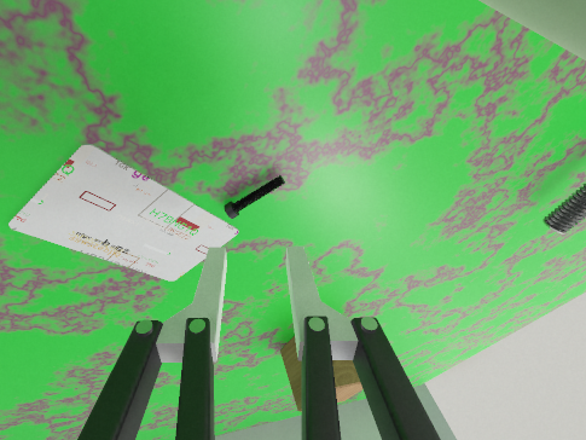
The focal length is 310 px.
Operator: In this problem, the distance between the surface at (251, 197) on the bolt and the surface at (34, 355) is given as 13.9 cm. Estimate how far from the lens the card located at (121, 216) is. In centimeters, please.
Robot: 9.8 cm
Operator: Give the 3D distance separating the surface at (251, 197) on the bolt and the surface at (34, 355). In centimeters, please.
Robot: 13.9 cm
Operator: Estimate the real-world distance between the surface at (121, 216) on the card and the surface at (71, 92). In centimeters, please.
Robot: 4.4 cm
